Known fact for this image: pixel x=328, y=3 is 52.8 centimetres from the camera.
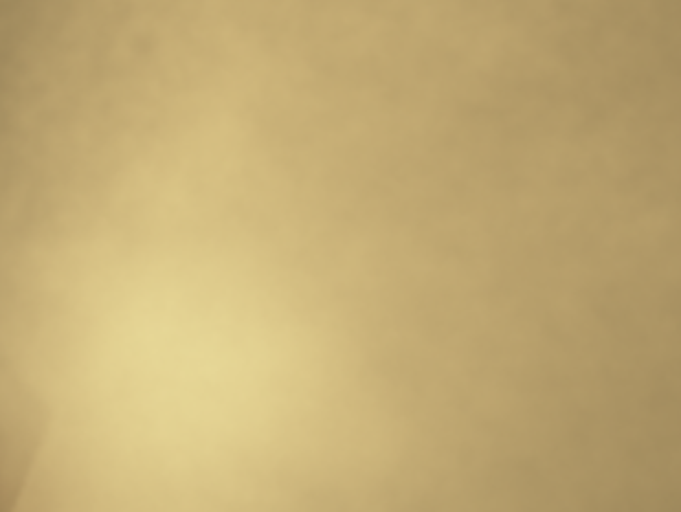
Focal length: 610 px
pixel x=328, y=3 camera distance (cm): 52.8
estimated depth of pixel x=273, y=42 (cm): 51.2
